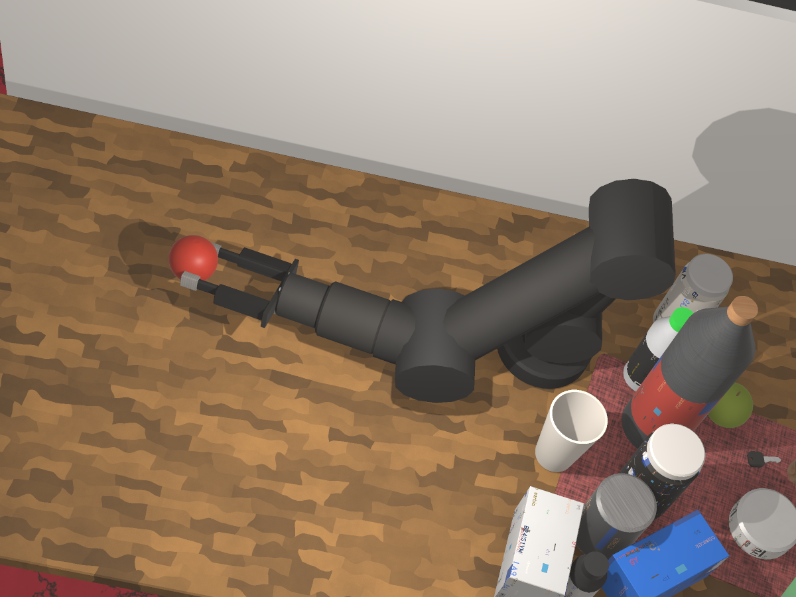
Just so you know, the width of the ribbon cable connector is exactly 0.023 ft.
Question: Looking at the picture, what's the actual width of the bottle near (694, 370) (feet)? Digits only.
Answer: 0.3

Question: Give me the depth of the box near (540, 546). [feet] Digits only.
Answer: 5.2

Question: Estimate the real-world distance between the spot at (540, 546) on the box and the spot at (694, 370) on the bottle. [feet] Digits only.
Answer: 0.9

